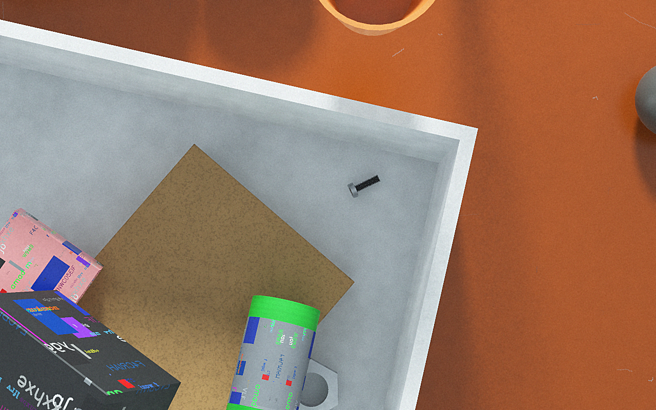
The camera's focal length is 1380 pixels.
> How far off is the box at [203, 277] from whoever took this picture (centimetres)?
98.3 cm.
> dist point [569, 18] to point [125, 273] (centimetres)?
38.3 cm.
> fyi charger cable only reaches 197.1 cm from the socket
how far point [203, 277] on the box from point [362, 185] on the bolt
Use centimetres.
13.8 cm.
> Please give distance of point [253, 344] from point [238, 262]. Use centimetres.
7.5 cm.
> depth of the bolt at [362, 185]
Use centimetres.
102.3 cm.
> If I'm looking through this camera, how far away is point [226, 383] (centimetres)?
97.9 cm.
